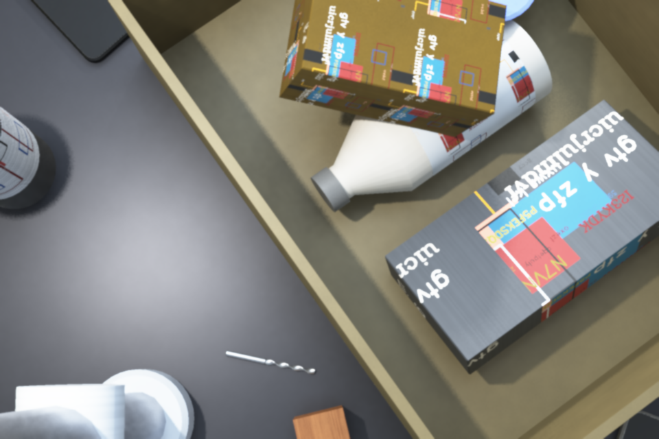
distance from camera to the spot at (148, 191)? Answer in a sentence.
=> Relative to the camera, the spot at (148, 191) sits at a depth of 26.5 inches.
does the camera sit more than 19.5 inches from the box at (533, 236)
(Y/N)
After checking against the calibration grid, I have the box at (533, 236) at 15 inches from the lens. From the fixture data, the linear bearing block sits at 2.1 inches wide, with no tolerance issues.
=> N
